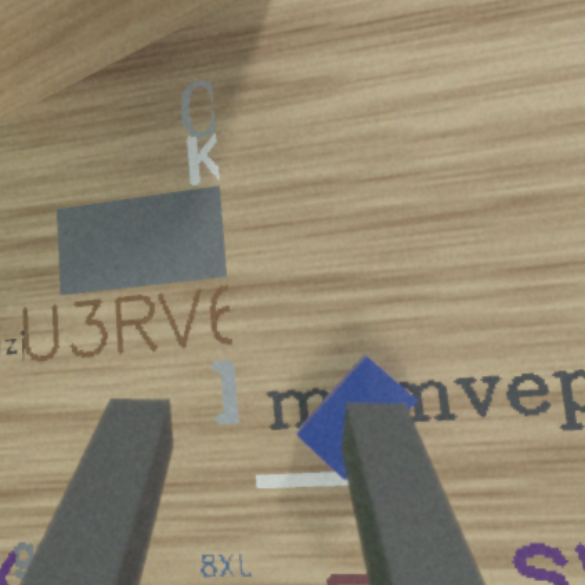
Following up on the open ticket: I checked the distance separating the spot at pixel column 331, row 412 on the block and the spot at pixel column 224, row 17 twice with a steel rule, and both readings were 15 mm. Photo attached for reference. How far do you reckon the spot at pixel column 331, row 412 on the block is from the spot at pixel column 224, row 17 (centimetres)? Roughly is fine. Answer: About 15 cm, going by the photo. Is 15 mm a typo?
